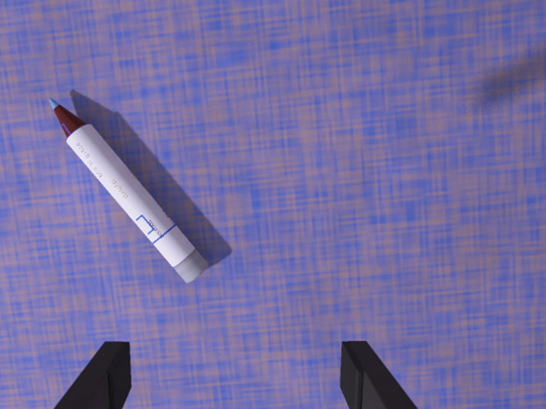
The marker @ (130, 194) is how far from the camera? 23.2cm
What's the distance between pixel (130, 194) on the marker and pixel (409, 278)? 18.4cm
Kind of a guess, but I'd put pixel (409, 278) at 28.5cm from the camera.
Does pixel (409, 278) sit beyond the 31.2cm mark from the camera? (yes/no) No
